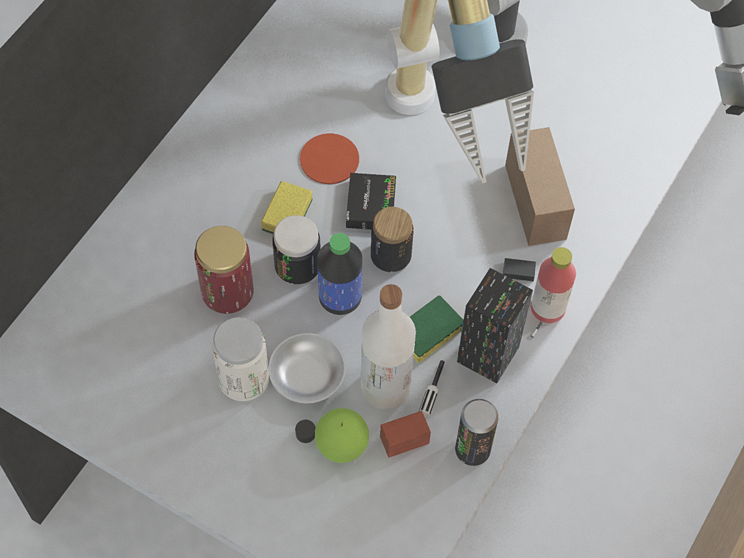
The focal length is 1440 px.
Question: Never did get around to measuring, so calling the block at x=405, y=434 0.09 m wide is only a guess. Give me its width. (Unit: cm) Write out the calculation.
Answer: Distance from the camera ≈ 211.8 cm
Endpoints: (399, 418), (410, 449)
Size in pixels = √((410 − 399)² + (449 − 418)²) = 33 px
Actual size = distance from the camera × size in pixels / focal length = 211.8 × 33 / 1440 = 4.9 cm
